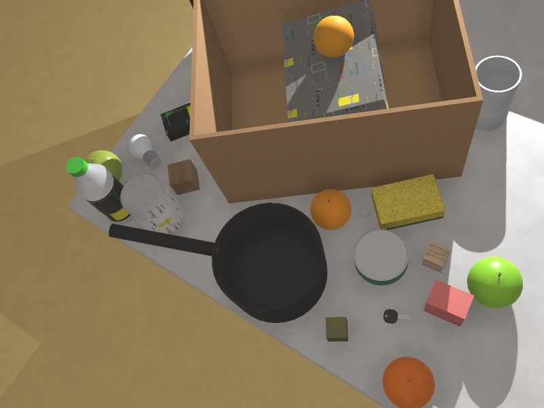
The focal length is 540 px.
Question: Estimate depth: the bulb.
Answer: ~0.995 metres

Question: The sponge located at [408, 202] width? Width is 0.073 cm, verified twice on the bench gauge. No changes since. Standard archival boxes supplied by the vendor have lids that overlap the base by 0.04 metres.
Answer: I think there's been a mix-up: it looks like 0.073 metres, not 0.073 cm.

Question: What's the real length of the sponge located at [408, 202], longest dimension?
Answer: ~0.105 metres

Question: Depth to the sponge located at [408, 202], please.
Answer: ~0.86 metres

